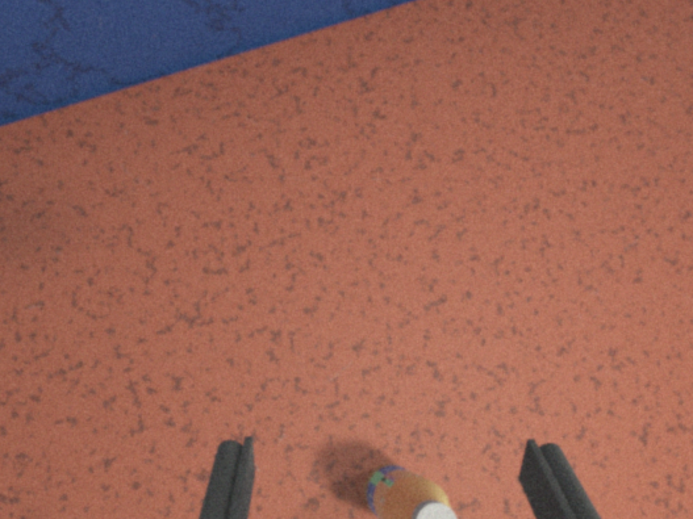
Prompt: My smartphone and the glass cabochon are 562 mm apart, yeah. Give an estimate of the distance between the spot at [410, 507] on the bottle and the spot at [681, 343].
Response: 395 mm.

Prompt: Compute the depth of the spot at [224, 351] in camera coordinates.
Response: 511 mm.

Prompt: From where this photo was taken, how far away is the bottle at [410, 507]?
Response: 374 mm.

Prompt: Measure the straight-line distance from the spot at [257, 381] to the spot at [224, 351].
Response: 45 mm.

